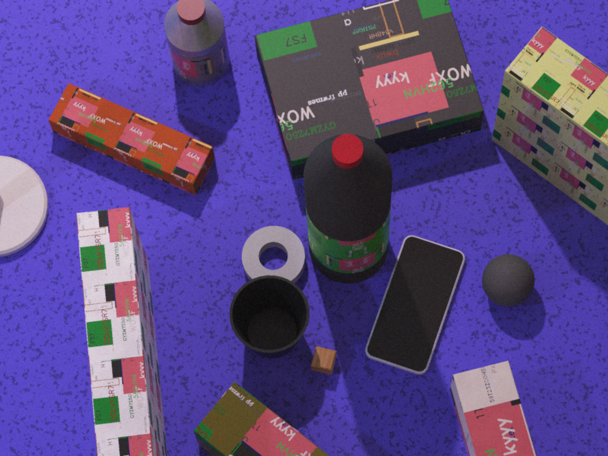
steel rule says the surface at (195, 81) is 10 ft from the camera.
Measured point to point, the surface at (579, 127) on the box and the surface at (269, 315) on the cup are 2 ft apart.
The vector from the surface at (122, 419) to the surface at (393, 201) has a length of 2 ft.
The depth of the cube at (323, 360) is 10 ft.
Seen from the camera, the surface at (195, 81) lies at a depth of 10 ft.
